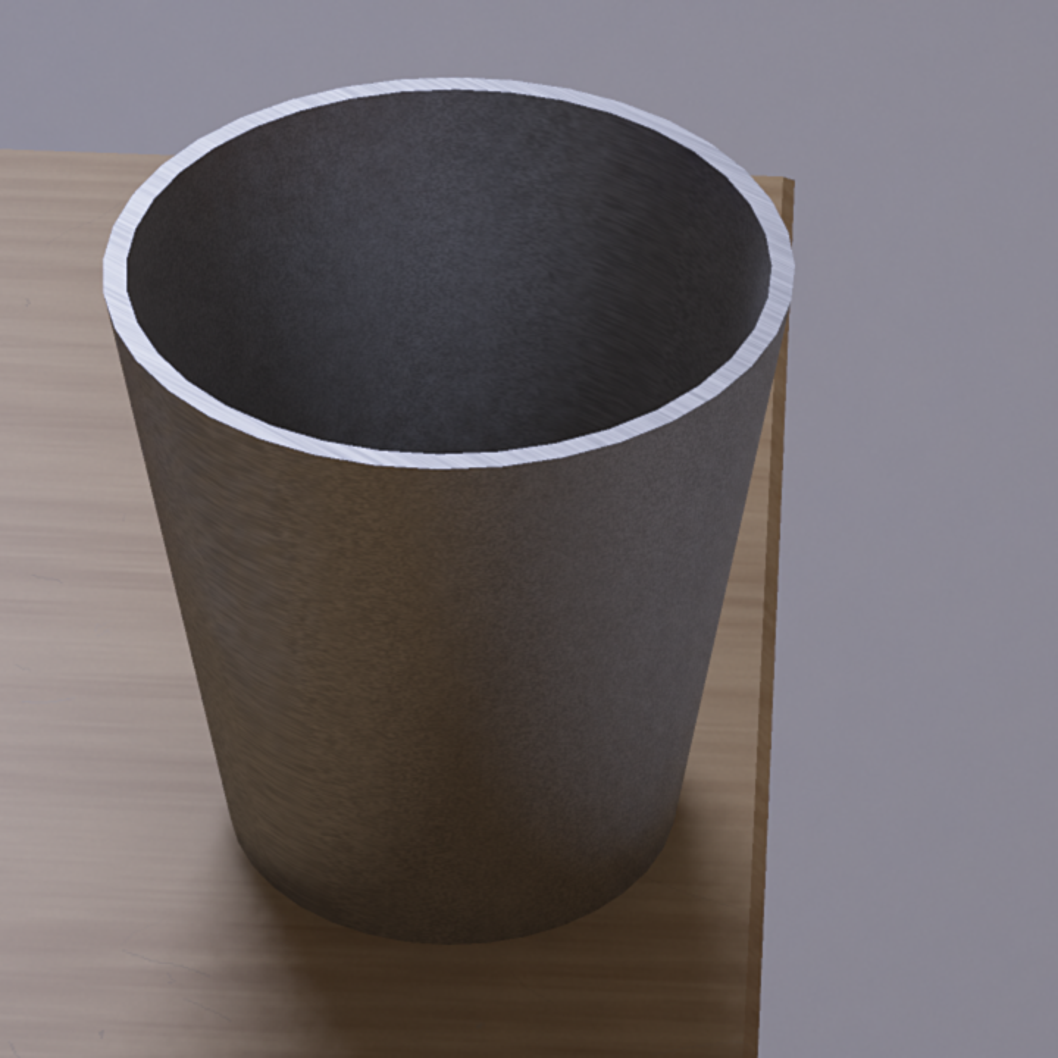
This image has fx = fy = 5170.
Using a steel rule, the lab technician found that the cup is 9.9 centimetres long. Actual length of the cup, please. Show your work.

True size ~ 9.9 cm, as given
So the length is 9.9 cm.
